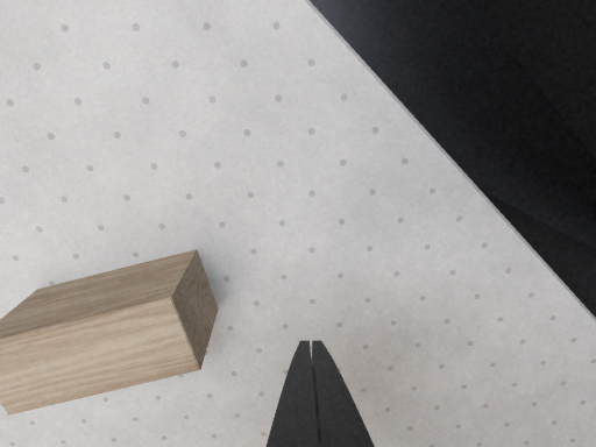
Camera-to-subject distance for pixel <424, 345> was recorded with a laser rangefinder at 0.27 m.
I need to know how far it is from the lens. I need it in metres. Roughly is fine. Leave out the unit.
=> 0.27
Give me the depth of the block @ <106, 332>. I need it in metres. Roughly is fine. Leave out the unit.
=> 0.19
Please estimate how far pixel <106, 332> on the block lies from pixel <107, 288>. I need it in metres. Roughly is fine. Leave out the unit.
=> 0.03
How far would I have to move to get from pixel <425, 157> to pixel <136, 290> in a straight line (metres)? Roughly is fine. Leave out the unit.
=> 0.17
